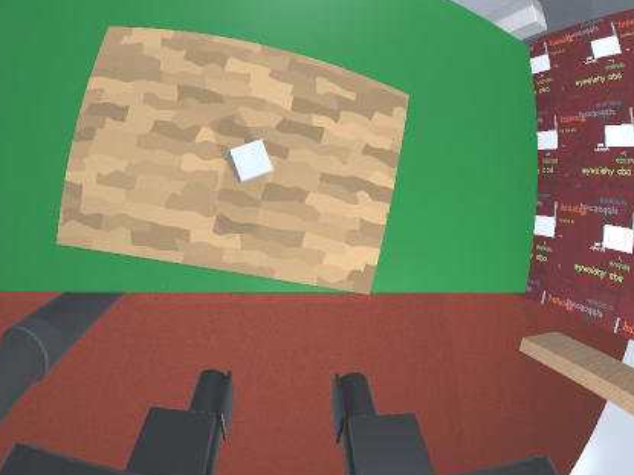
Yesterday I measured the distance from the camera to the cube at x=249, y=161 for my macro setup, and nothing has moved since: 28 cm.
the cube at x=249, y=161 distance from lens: 28 cm.
